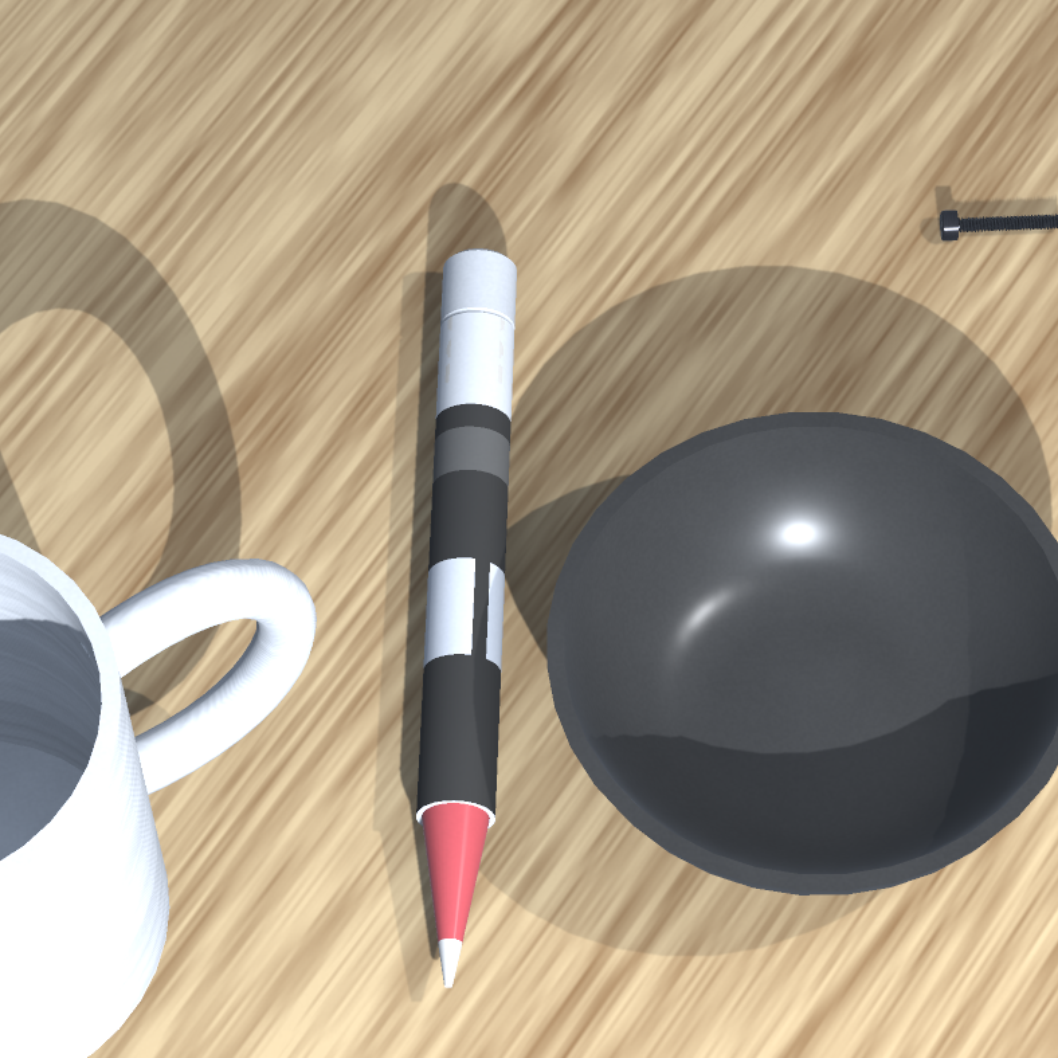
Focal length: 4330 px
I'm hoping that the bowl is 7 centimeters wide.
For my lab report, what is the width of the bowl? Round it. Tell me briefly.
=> About 9 centimeters across.
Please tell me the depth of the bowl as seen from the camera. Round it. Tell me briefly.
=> 76 centimeters.
